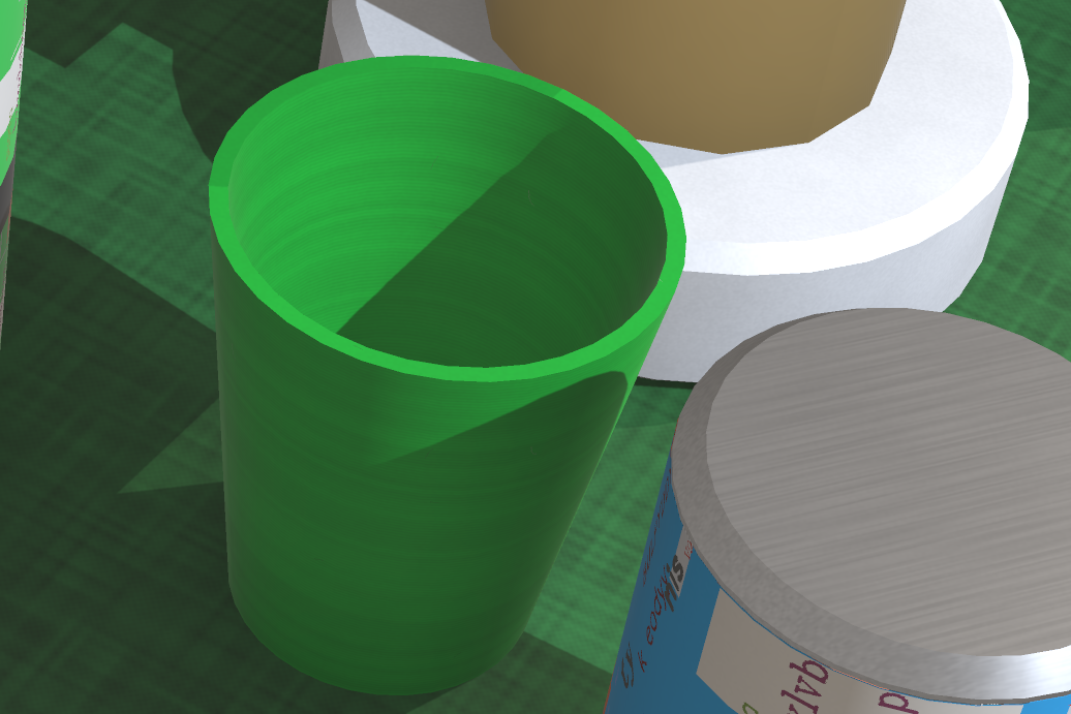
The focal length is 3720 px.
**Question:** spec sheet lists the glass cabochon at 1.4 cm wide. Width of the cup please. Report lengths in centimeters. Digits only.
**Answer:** 7

